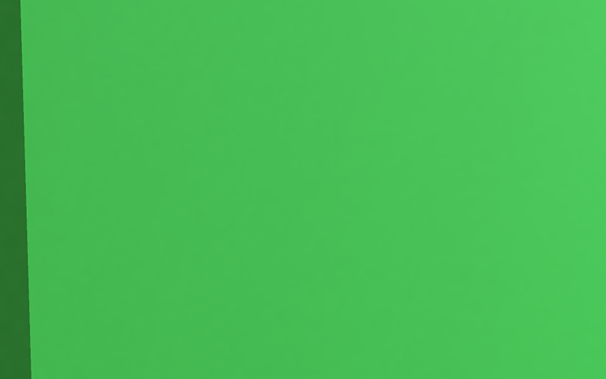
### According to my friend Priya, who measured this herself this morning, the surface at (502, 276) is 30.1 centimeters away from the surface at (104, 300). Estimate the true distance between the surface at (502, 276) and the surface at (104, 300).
30.1 centimeters

